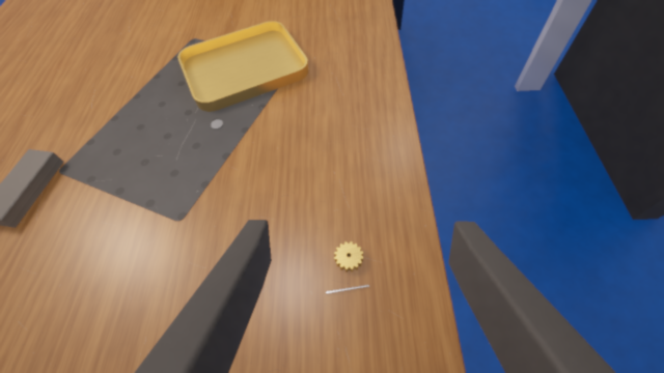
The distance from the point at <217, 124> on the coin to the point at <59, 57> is 43cm.
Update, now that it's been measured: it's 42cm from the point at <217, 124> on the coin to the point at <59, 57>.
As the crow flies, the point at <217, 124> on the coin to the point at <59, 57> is 42cm.
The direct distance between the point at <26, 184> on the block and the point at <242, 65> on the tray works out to 39cm.
